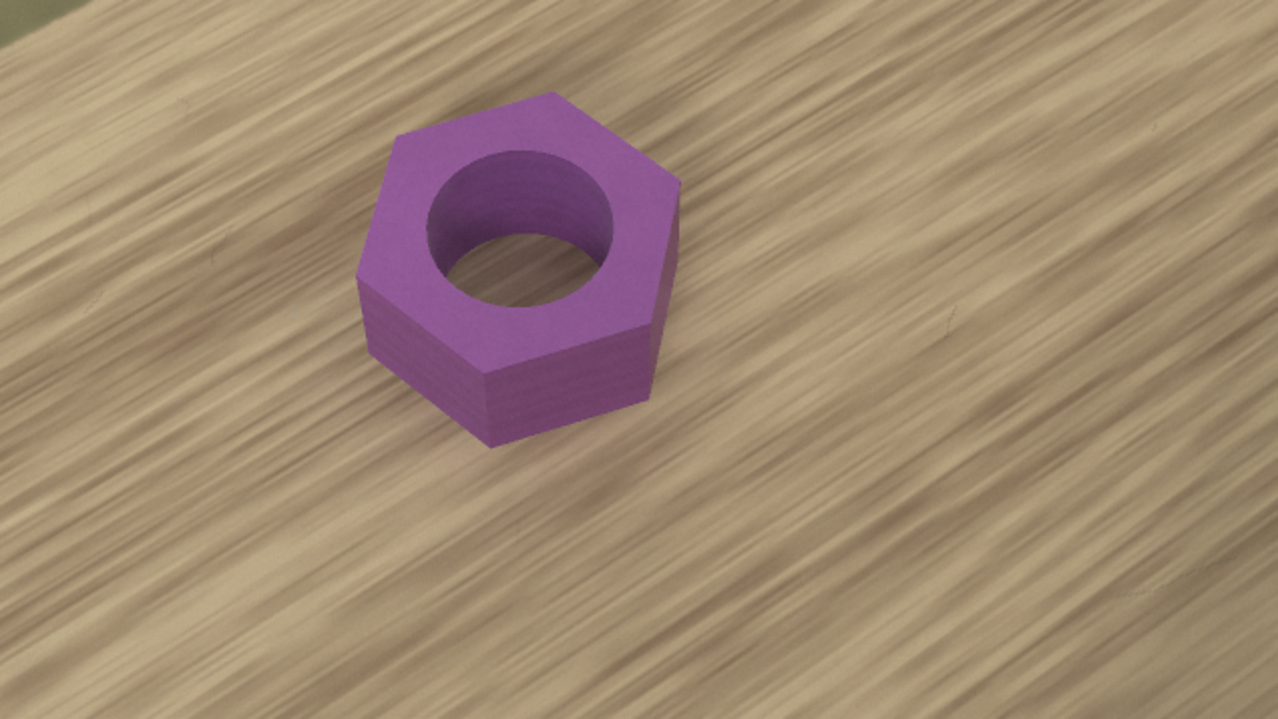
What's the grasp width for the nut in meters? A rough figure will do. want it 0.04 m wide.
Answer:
That'd be about 0.03 m.
